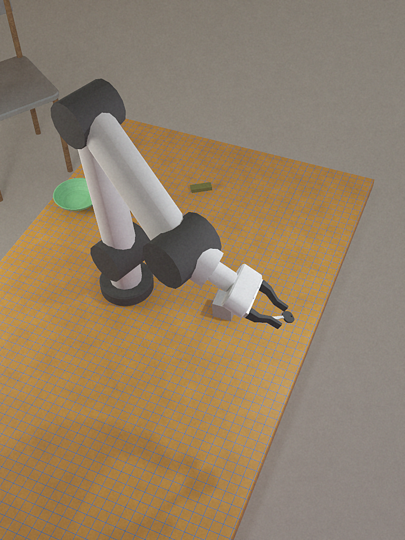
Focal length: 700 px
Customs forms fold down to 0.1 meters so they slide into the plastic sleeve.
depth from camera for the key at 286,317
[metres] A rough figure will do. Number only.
1.4
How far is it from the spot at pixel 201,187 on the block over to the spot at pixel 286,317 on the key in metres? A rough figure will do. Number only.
0.8
